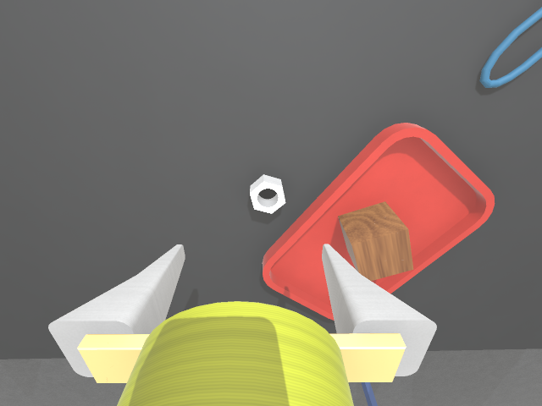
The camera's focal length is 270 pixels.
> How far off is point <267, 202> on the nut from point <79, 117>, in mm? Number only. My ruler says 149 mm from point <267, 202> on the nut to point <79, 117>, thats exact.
149
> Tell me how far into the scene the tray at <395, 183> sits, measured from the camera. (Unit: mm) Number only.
221
